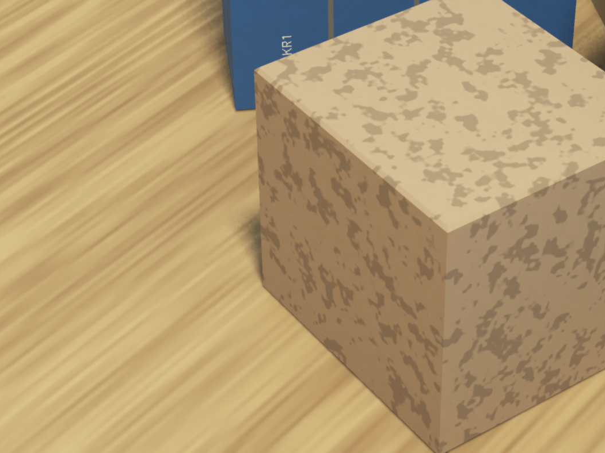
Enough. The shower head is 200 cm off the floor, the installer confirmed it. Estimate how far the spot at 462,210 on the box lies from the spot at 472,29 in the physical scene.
About 6.4 cm

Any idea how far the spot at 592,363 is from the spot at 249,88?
About 13 cm

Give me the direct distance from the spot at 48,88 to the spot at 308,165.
About 13.2 cm

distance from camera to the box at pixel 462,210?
About 36.3 cm

